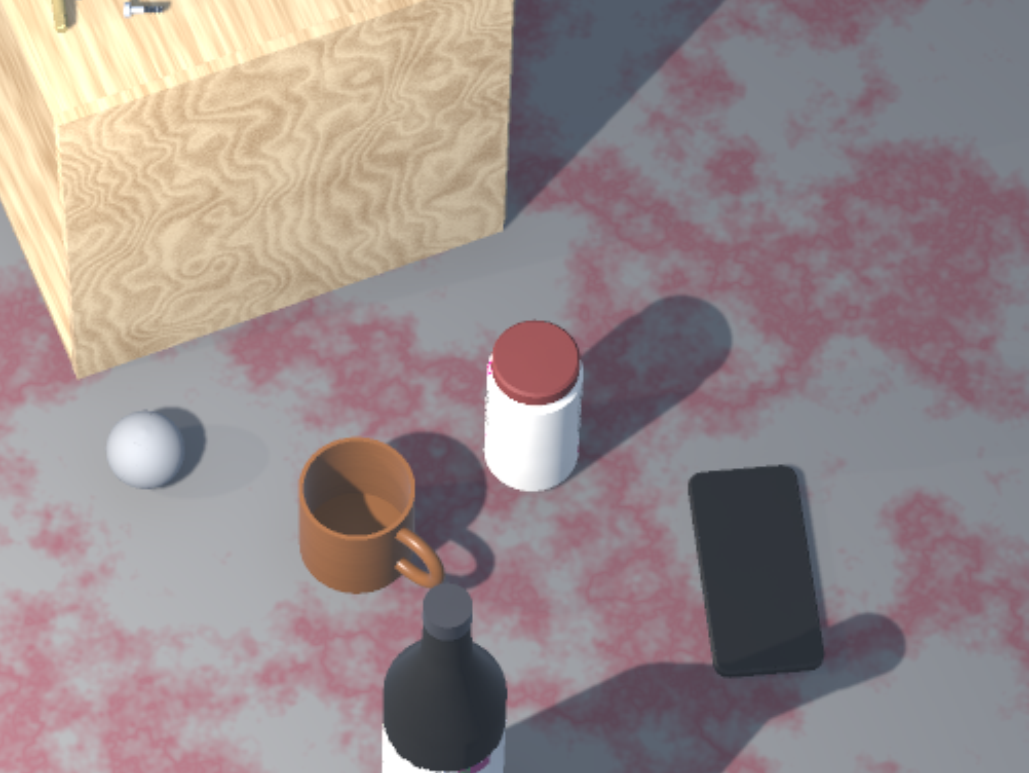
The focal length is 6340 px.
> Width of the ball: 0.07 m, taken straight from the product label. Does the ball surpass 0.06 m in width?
yes
